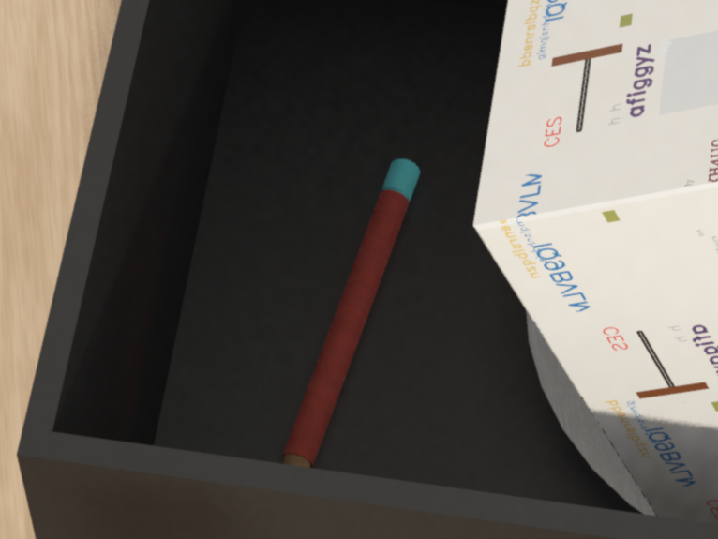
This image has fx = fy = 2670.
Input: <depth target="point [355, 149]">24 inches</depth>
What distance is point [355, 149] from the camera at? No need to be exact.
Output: 24 inches
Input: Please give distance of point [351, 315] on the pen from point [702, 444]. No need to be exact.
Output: Around 5 inches
